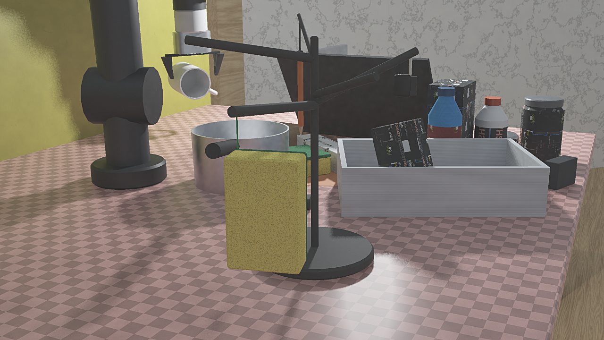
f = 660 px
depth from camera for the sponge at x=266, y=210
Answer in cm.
63.1cm
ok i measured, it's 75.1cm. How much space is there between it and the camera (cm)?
75.1cm
